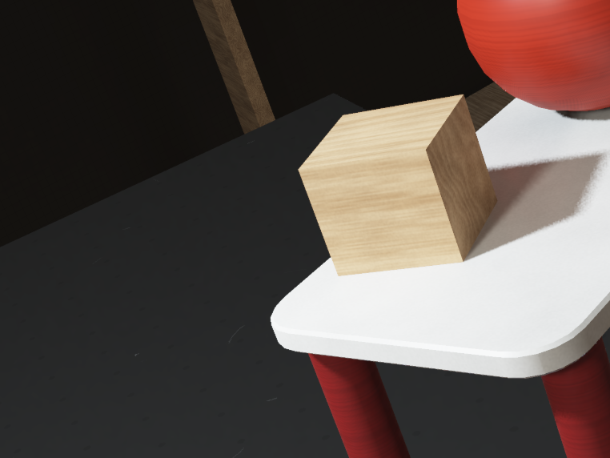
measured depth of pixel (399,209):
411 mm
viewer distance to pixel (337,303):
415 mm
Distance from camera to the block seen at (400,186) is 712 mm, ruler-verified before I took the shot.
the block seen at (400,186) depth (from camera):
712 mm
